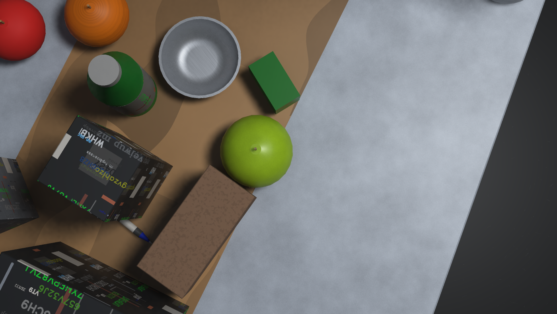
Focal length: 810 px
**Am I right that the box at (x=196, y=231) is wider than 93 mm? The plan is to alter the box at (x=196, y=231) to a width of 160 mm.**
No.

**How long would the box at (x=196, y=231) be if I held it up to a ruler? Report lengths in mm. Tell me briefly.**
Roughly 130 mm at its longest.

